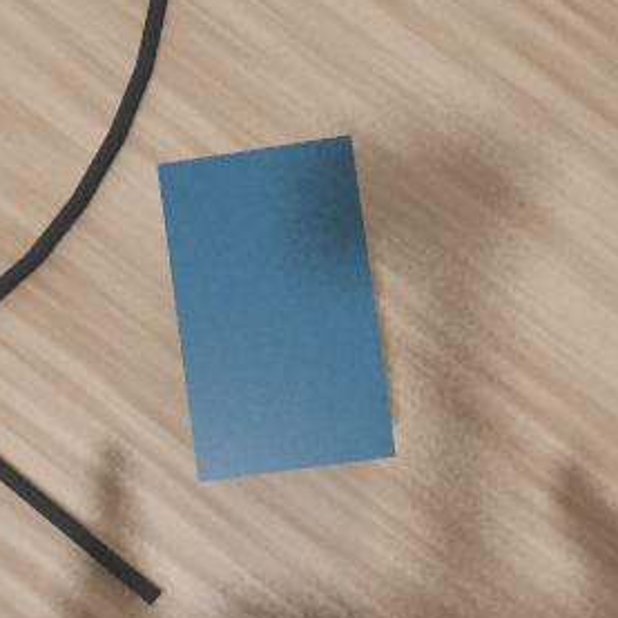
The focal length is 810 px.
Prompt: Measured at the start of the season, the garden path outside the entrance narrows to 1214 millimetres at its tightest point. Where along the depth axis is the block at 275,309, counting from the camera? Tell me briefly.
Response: Depth: 183 millimetres.

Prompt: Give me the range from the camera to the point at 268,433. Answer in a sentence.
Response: It's 177 millimetres away.

